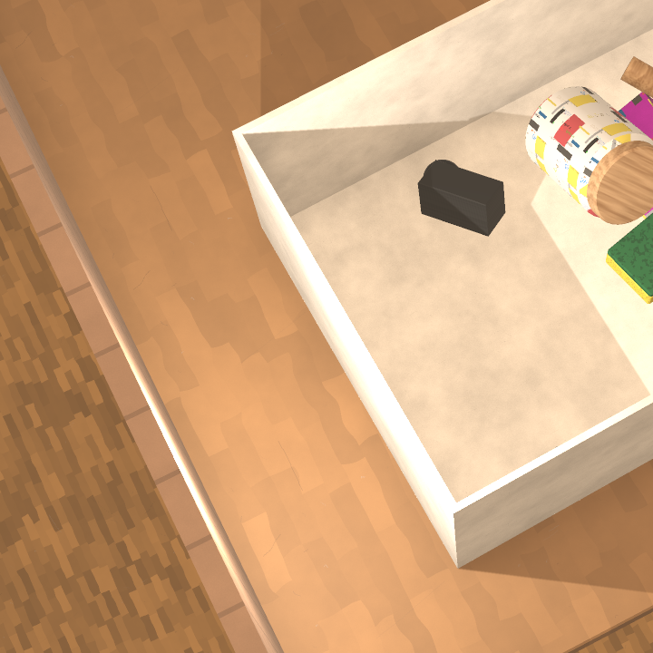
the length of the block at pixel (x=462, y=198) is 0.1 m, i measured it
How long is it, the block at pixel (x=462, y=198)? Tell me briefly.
According to the information above, 0.1 m.
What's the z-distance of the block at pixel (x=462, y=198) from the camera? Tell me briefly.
Depth: 2 m.
